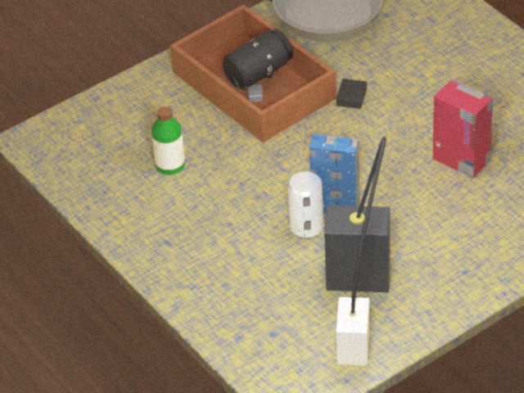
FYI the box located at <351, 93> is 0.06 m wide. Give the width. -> 0.06 m
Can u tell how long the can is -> about 0.14 m
